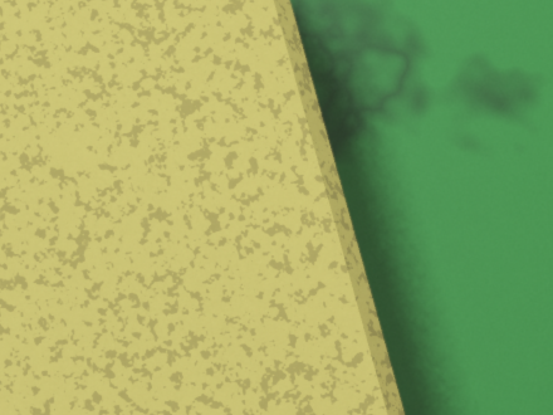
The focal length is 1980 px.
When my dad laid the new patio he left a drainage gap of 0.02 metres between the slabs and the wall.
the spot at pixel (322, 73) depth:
0.242 metres
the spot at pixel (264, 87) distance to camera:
0.199 metres
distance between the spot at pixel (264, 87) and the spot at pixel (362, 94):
0.044 metres
